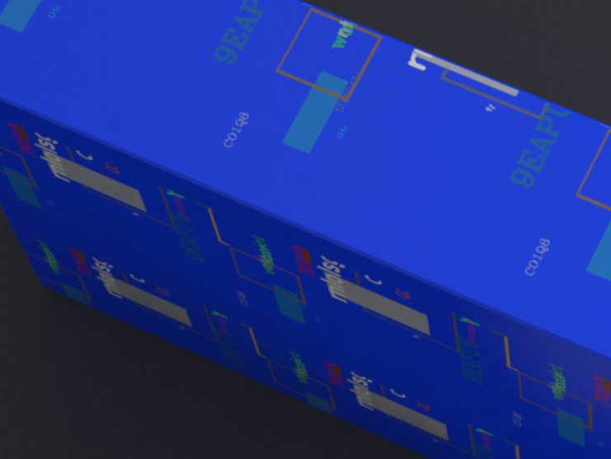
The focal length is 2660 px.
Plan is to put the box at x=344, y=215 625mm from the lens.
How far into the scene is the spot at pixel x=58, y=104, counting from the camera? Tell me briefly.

700mm, roughly.

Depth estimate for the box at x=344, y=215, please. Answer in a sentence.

It's roughly 679mm from the lens.

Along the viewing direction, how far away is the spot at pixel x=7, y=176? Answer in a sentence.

Its depth is about 761mm.

